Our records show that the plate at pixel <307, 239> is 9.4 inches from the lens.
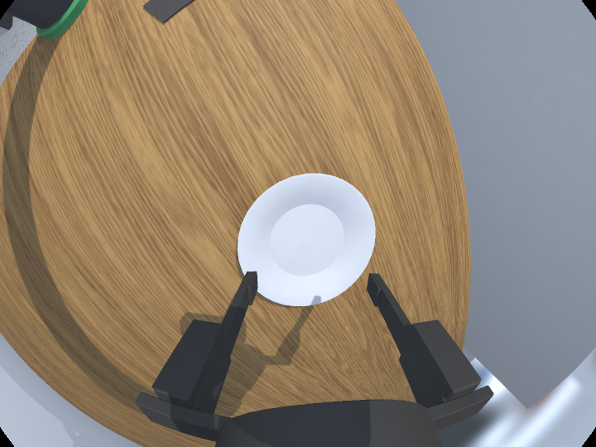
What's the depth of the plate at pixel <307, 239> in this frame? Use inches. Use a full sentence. The range from the camera to the plate at pixel <307, 239> is 9.4 inches.
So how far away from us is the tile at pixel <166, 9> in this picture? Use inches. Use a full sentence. The camera depth at the tile at pixel <166, 9> is 5 inches.
